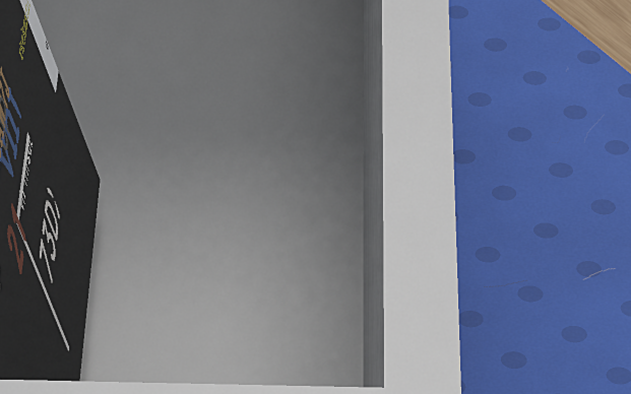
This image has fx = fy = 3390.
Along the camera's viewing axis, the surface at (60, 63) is 0.969 m out.
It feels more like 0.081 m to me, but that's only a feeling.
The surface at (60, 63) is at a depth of 0.969 m.
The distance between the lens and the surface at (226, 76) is 0.965 m.
